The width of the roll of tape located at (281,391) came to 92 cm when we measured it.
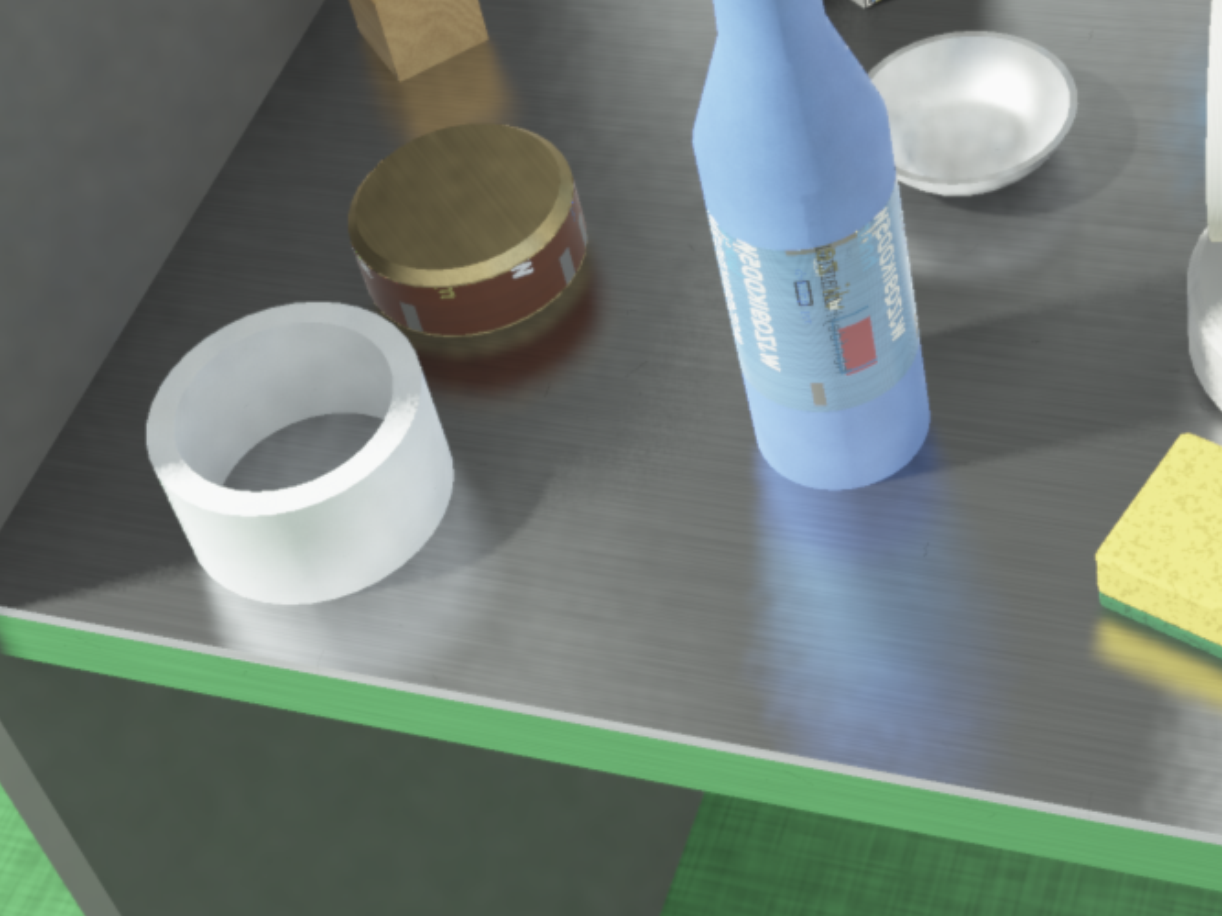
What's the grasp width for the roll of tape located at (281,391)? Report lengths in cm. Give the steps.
92 cm can't be right, so I'll go by the picture.
Distance from the camera ≈ 84.7 cm
Endpoints: (176, 511), (429, 395)
Size in pixels = √((429 − 176)² + (511 − 395)²) = 278 px
Focal length ≈ 2550 px
True size = distance from the camera × size in pixels / focal length = 84.7 × 278 / 2550 = 9.2 cm
